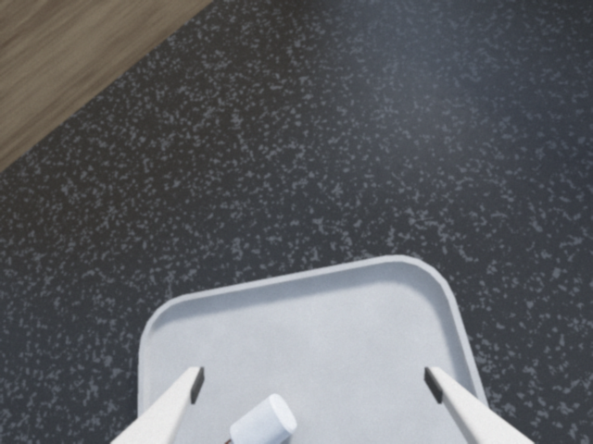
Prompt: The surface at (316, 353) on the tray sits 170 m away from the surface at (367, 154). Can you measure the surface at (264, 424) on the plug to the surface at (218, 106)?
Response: 285 mm

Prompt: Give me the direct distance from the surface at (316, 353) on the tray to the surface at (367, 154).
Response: I think there's been a mix-up: it looks like 168 mm, not 170 m.

